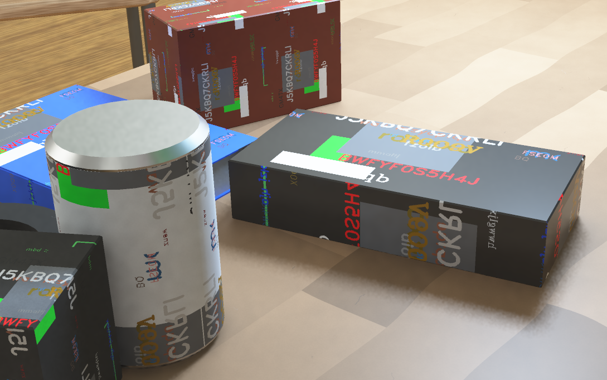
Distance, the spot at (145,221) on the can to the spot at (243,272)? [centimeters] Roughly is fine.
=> Approximately 12 centimeters.
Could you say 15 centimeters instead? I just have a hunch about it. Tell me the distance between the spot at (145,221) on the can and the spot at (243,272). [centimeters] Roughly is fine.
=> Somewhere around 12 centimeters.
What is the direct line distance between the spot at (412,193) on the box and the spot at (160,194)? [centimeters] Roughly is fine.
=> I get 16 centimeters.
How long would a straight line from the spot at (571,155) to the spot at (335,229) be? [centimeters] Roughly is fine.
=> Looks like 14 centimeters.
